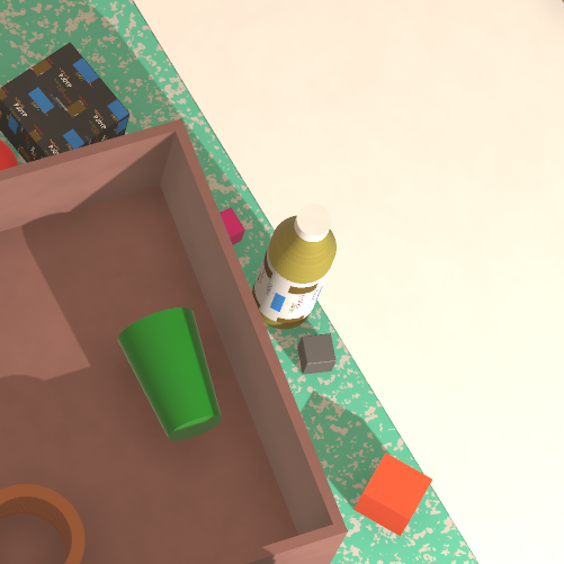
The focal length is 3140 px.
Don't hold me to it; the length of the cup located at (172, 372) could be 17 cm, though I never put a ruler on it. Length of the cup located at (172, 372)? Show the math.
Depth ≈ 274.2 cm
Endpoints: (150, 315), (207, 430)
Apparent size = √((207 - 150)² + (430 - 315)²) = 128 px
Real size = depth · apparent size / focal length = 274.2 · 128 / 3140 = 11.2 cm
